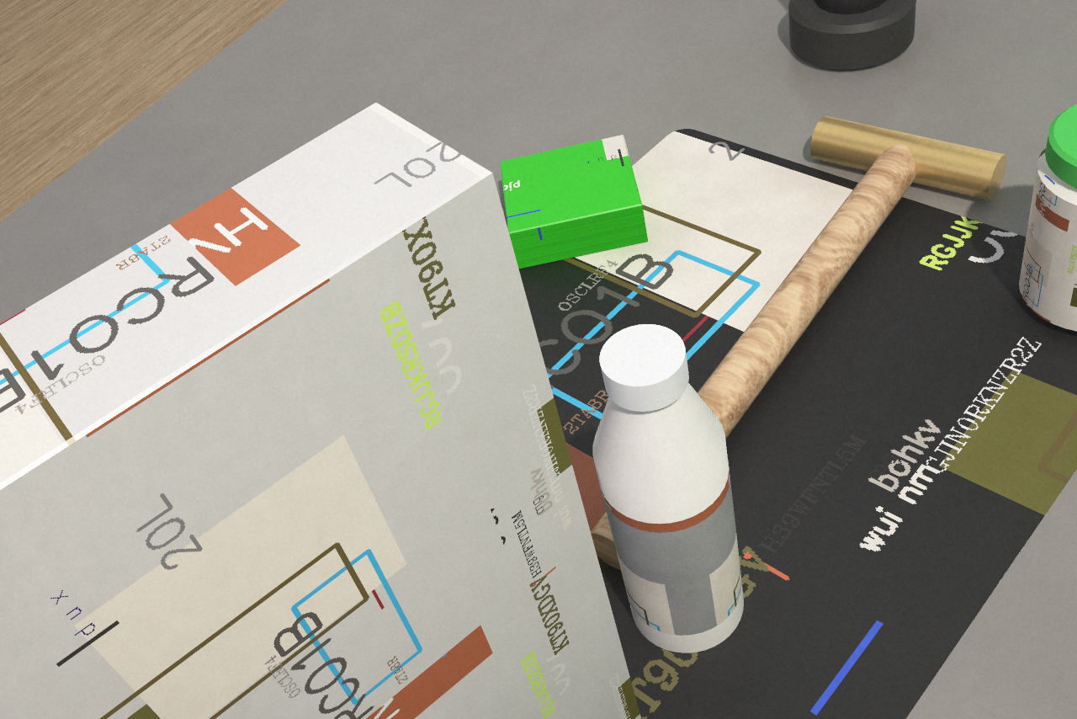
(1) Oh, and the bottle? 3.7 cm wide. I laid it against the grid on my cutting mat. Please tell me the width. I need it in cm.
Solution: 3.7 cm
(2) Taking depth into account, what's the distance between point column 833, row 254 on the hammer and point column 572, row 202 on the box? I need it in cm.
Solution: 12.2 cm
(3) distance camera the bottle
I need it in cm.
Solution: 30.6 cm
